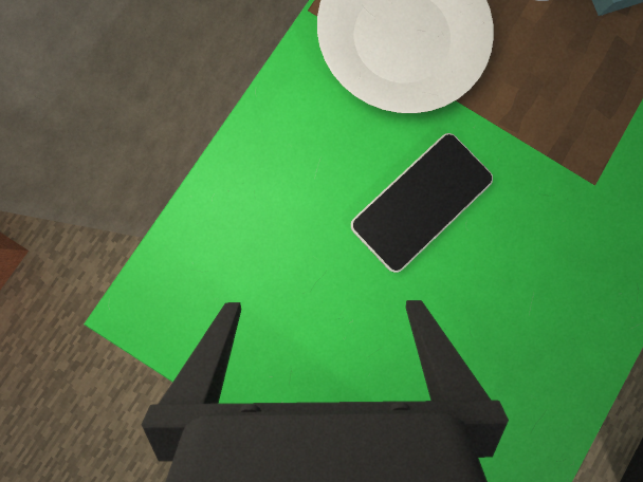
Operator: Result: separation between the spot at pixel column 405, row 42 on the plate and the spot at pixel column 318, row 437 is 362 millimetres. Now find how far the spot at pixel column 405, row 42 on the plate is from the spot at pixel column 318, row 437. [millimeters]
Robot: 362 millimetres.
